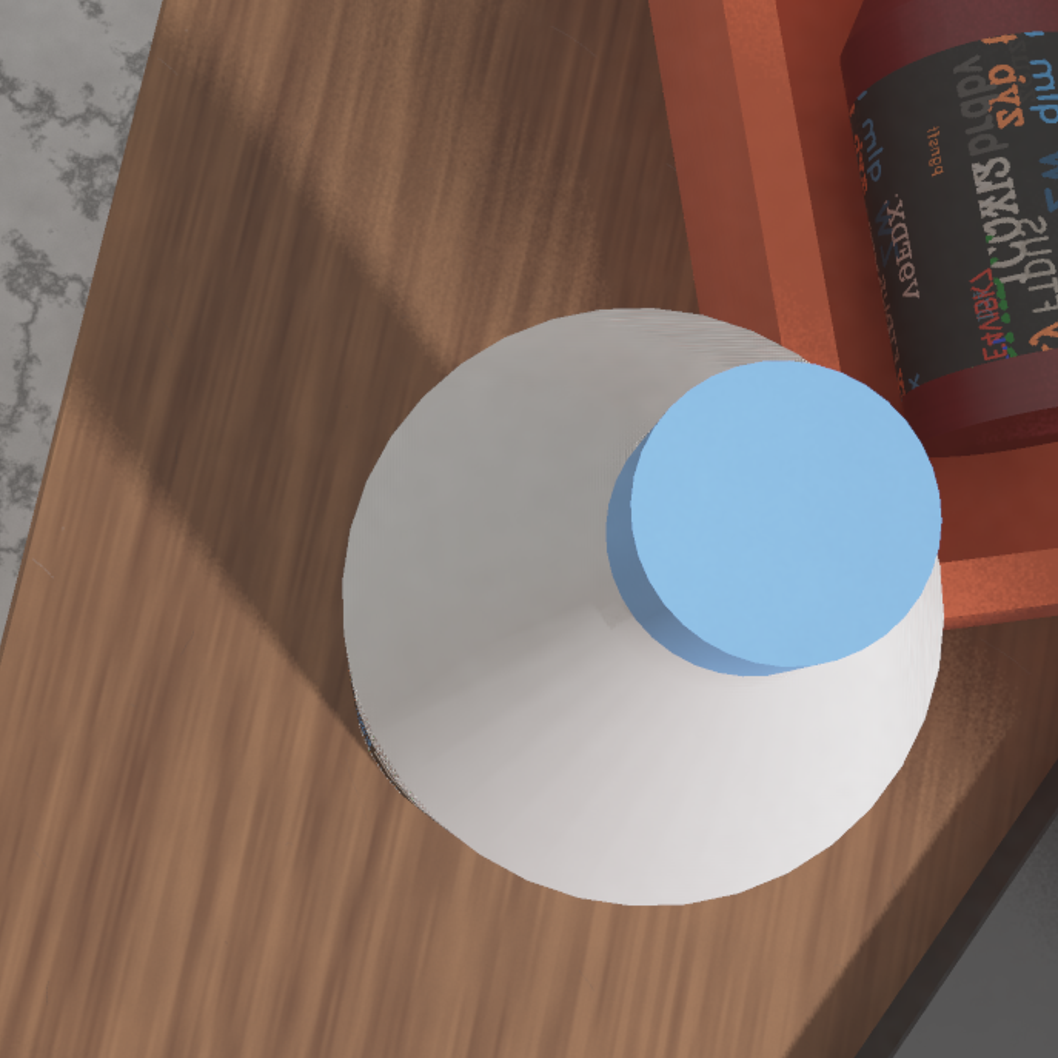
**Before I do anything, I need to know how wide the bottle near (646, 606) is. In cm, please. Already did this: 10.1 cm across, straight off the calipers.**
10.1

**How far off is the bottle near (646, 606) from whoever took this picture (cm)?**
18.7

